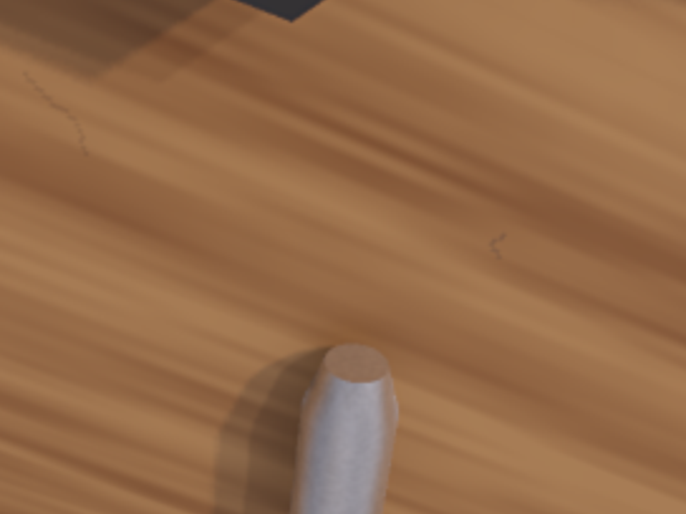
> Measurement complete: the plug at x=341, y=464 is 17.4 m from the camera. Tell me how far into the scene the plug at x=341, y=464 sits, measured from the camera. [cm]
17.4 m can't be right. It looks like about 17.4 cm.
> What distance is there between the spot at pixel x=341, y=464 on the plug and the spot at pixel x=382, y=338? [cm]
Around 1.6 cm, point to point.
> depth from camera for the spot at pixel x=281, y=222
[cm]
The spot at pixel x=281, y=222 sits about 16.9 cm away.
